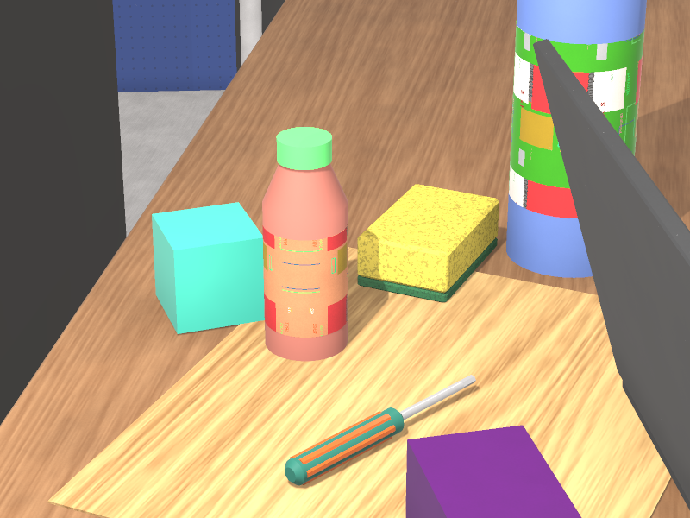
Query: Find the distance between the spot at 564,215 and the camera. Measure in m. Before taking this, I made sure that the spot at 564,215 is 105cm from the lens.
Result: 1.05
